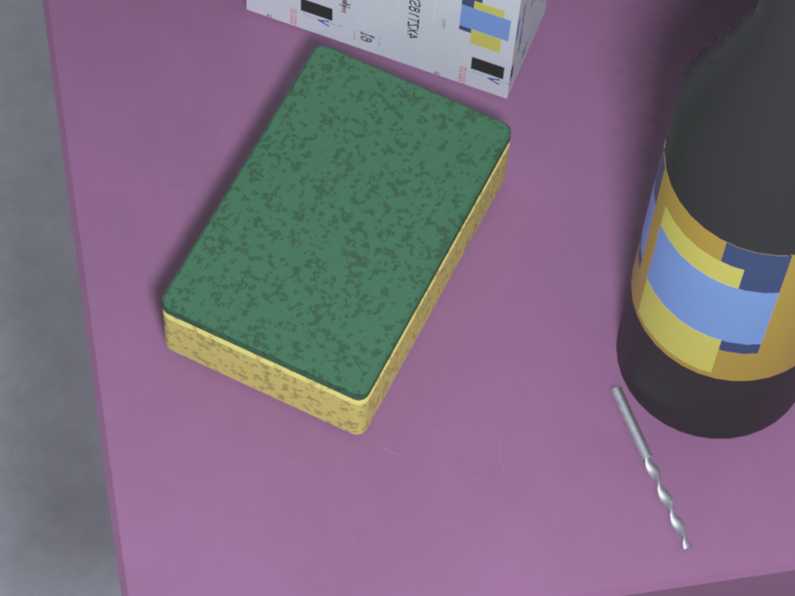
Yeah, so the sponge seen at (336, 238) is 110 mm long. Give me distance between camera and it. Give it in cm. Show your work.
Physical span = 11.0 cm (given)
Edge pixels: (251, 386), (417, 85)
Span in pixels = √((417 - 251)² + (386 - 85)²) = 344 px
Focal length ≈ 2570 px
Distance from the camera = focal length × physical span / span in pixels = 2570 × 11.0 / 344 = 82.2 cm
